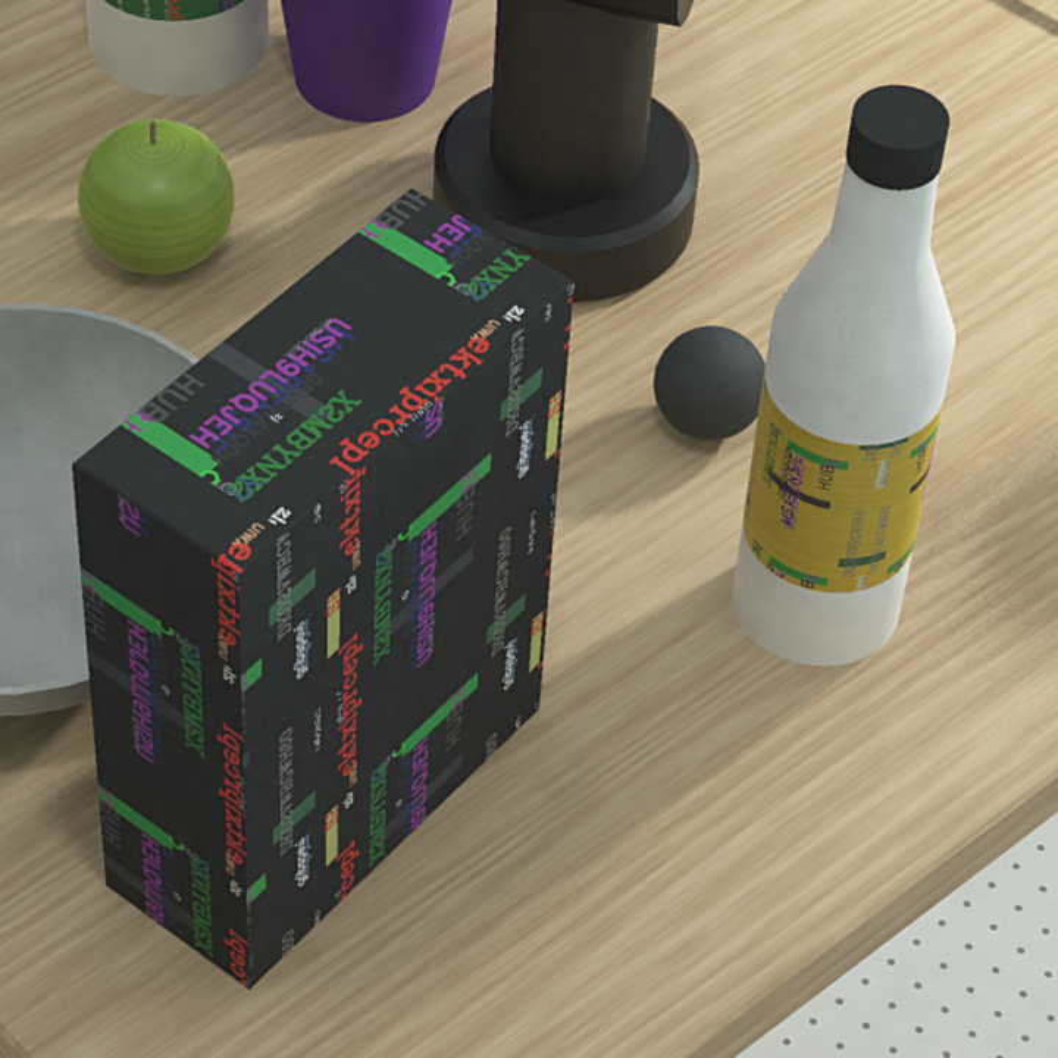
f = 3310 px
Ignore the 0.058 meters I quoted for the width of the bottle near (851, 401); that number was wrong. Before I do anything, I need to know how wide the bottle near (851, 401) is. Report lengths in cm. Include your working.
Depth ≈ 108.6 cm
Endpoints: (767, 357), (943, 392)
Size in the image = √((943 − 767)² + (392 − 357)²) = 179 px
Physical size = depth × size in the image ÷ focal length = 108.6 × 179 ÷ 3310 = 5.9 cm
